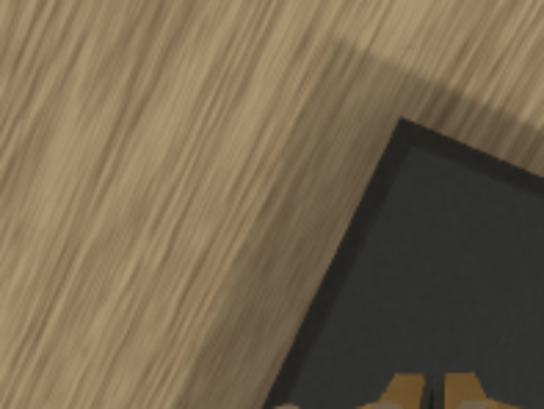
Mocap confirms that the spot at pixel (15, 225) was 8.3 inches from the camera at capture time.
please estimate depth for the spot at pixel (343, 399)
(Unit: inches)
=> around 8.1 inches
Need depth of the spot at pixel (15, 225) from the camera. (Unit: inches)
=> 8.3 inches
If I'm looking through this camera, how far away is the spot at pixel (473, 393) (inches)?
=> around 5.2 inches
